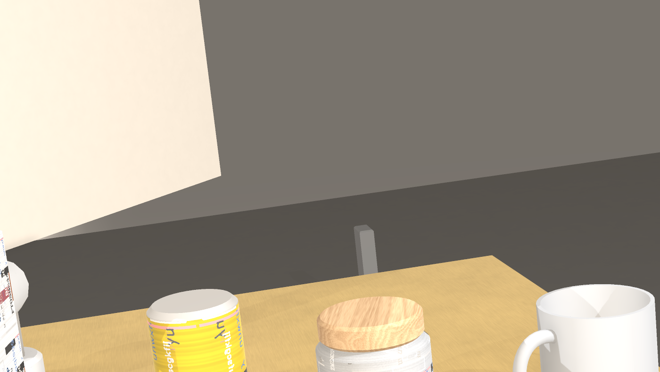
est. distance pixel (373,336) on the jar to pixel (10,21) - 455.2 centimetres.
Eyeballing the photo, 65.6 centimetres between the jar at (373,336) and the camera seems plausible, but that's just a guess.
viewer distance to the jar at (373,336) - 61.6 centimetres.
